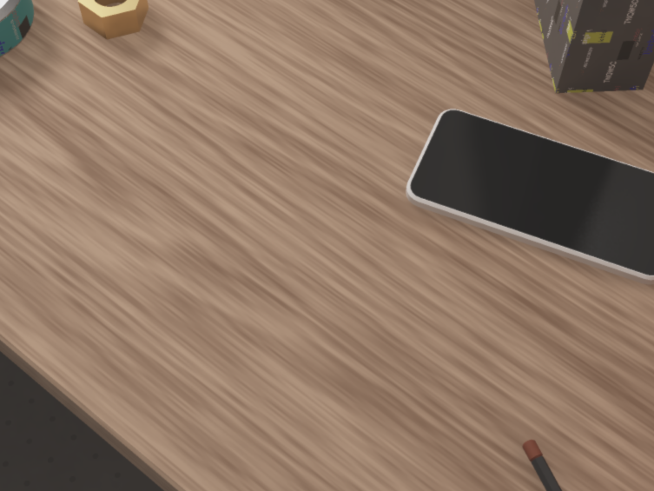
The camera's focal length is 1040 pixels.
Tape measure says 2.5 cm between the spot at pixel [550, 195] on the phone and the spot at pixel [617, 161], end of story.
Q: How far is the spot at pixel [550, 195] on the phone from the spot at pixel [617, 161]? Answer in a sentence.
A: I get 2.5 cm.
